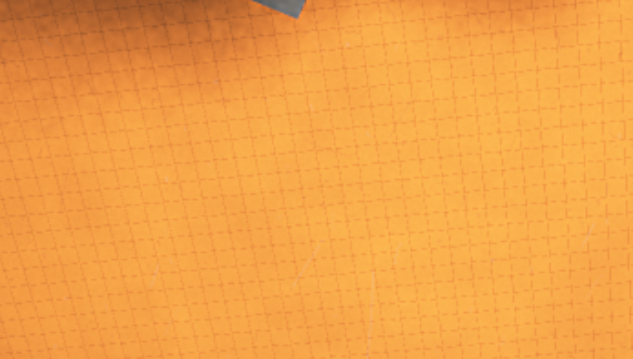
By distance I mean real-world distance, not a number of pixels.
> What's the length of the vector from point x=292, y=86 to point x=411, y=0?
62mm
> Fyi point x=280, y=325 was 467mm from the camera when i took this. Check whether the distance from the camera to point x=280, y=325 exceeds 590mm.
no
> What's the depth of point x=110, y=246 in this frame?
459mm
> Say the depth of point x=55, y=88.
429mm
